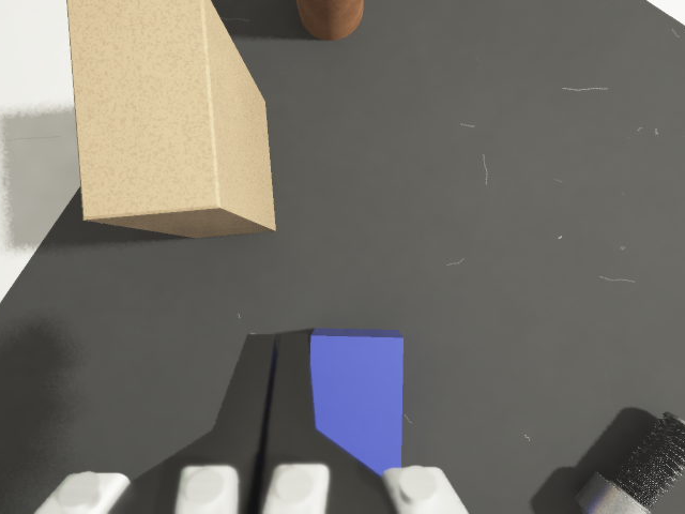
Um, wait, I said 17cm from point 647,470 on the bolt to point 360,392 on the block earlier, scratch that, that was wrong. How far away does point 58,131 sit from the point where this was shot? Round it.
23cm
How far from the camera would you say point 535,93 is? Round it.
23cm
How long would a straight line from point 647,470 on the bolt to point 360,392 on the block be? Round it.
13cm
